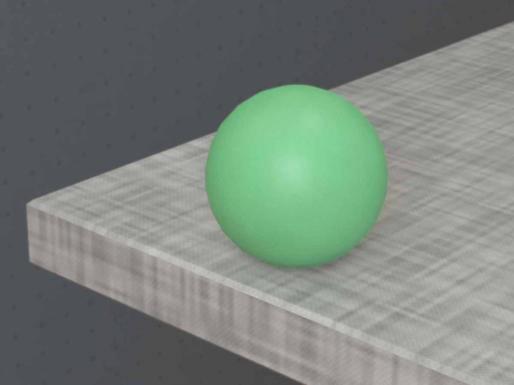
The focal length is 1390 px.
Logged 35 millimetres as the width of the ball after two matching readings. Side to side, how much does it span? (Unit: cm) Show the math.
Actual size ≈ 3.5 cm, as given
No estimate is needed, so the answer is 3.5 cm.
